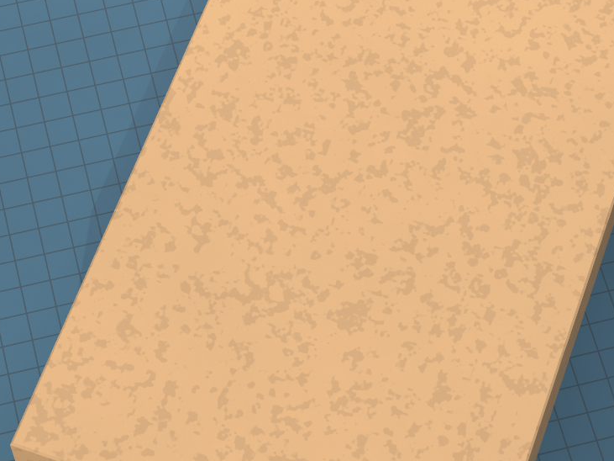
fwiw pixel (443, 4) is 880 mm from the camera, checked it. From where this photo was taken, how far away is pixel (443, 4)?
880 mm
